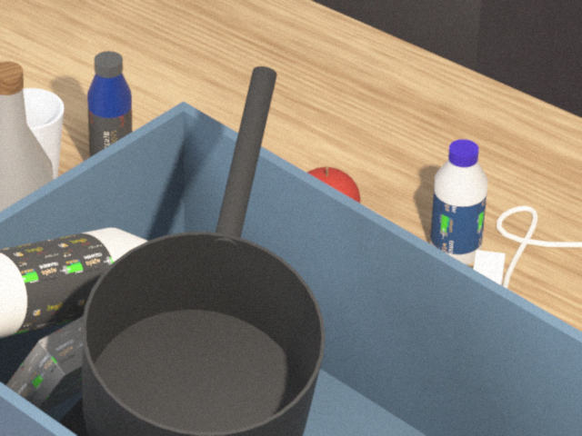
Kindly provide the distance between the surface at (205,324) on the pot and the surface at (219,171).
24 cm.
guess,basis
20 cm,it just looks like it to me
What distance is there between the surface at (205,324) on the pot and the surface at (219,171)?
24 cm.
